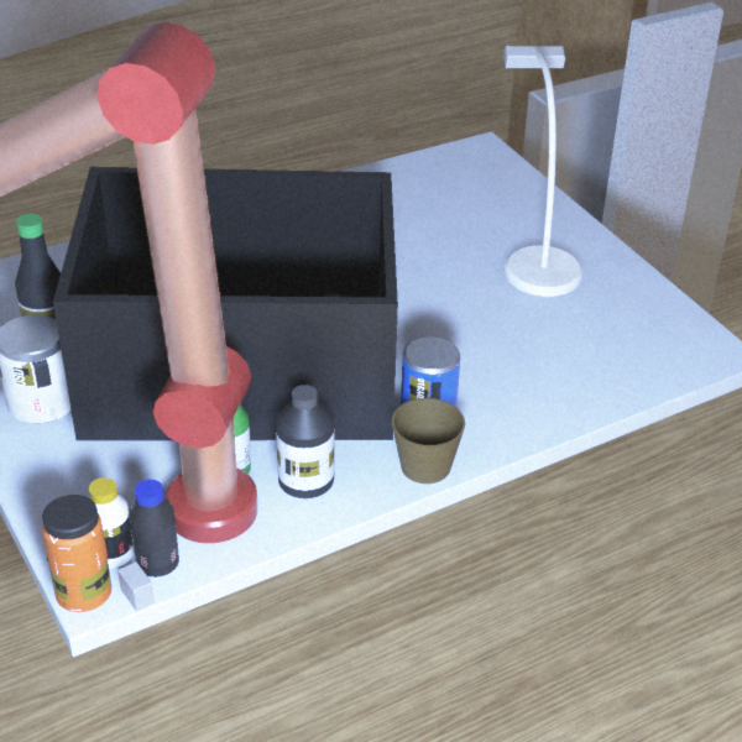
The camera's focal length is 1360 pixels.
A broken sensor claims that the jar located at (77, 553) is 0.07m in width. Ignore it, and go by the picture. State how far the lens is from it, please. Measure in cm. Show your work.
True span ≈ 5.9 cm
Edge pixels: (49, 558), (106, 547)
Apparent span = √((106 − 49)² + (558 − 547)²) = 58 px
Distance from the camera = focal length × true span / apparent span = 1360 × 5.9 / 58 = 138.3 cm
